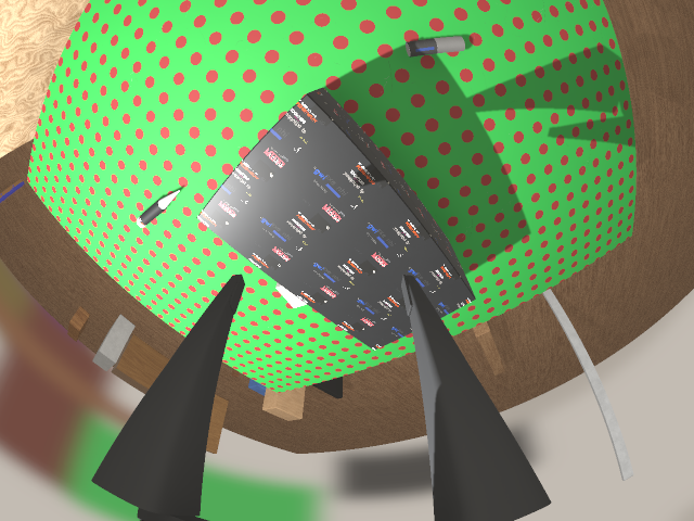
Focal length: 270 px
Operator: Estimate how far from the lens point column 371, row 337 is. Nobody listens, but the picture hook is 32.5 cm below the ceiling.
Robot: approx. 26 cm
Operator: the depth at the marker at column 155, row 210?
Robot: approx. 26 cm
